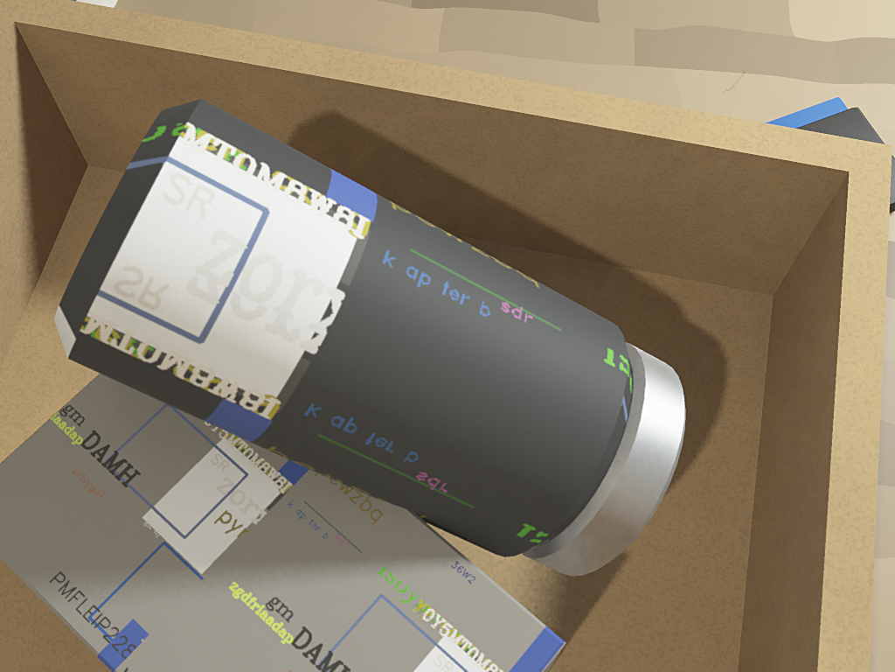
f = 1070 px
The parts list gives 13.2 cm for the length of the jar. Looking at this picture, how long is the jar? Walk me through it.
Actual size: about 13.2 cm (given)
Answer: 13.2 cm
